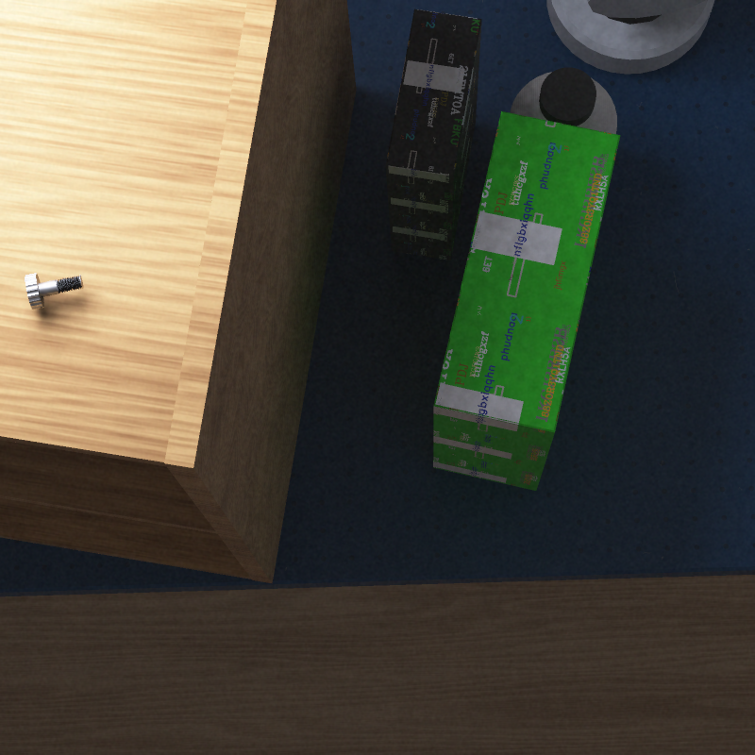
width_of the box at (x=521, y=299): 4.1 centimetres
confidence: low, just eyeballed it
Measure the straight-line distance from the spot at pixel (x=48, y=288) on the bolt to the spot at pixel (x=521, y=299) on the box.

about 33.1 centimetres

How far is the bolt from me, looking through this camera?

about 92.3 centimetres

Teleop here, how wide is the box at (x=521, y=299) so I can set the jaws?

about 6.2 centimetres

